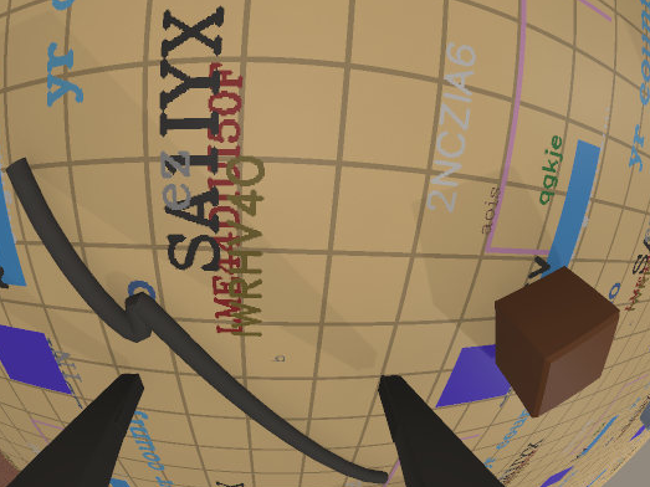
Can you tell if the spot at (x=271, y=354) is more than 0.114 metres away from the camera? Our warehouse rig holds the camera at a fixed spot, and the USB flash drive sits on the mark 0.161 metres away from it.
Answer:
Nope
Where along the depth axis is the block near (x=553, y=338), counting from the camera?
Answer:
Around 0.073 metres
